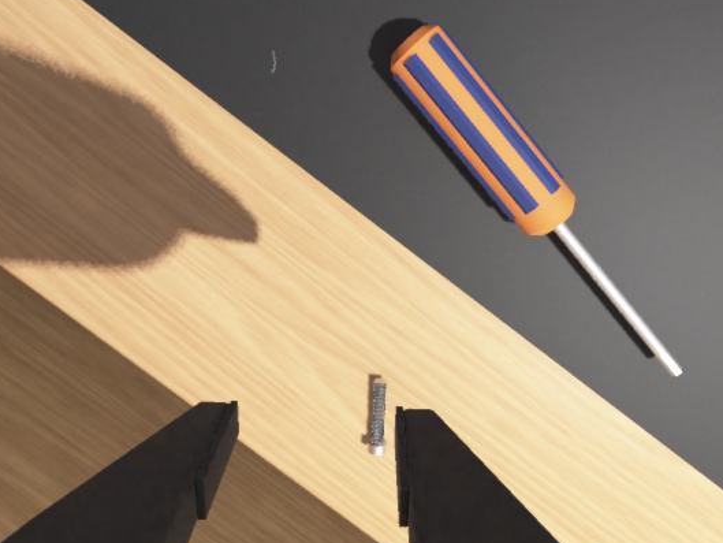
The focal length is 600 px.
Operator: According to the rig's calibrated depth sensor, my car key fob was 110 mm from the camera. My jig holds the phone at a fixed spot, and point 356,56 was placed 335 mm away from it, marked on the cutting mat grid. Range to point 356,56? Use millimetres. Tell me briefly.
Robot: Depth: 335 mm.
